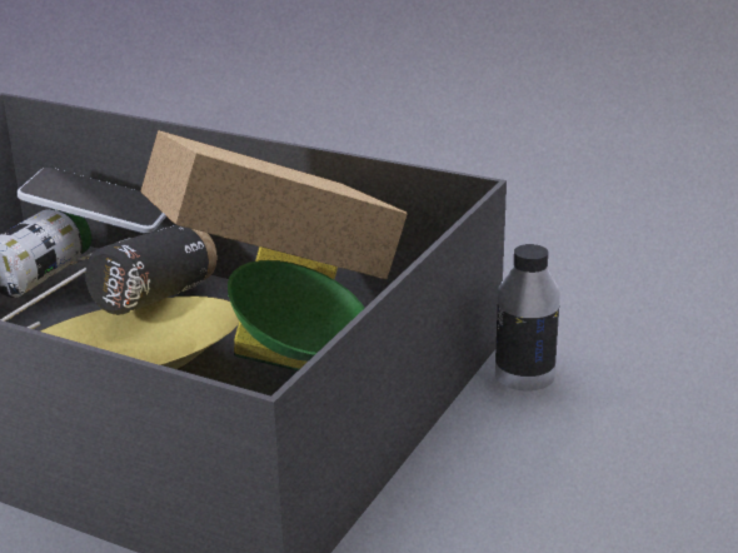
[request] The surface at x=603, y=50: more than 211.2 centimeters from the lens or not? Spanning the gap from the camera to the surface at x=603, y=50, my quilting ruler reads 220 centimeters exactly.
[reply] yes
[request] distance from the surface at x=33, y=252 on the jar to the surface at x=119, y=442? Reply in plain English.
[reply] Taking depth into account, the surface at x=33, y=252 on the jar and the surface at x=119, y=442 are 42 centimeters apart.
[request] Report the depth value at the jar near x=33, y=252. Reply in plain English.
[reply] The camera depth at the jar near x=33, y=252 is 125.4 centimeters.
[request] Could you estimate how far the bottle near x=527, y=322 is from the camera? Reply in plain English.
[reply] The bottle near x=527, y=322 has a depth from the camera of 112.1 centimeters.
